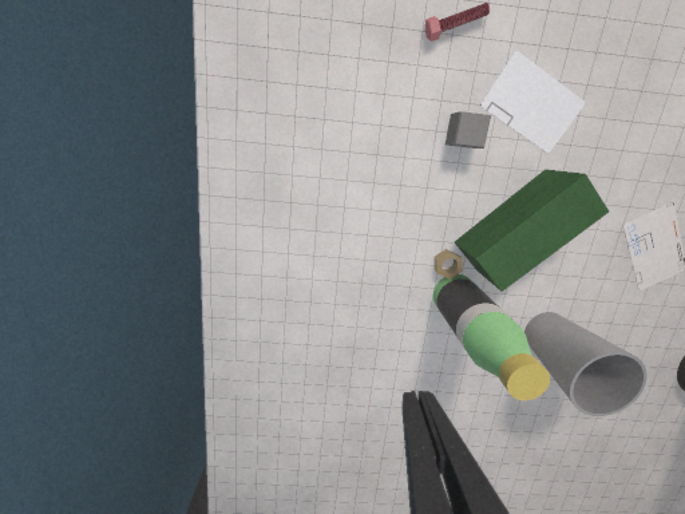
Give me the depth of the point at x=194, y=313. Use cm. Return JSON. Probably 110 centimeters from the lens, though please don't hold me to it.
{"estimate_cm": 90.7}
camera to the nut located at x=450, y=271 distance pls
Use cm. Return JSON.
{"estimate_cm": 36.9}
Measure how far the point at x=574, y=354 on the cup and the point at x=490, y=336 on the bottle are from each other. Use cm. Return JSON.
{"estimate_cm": 11.5}
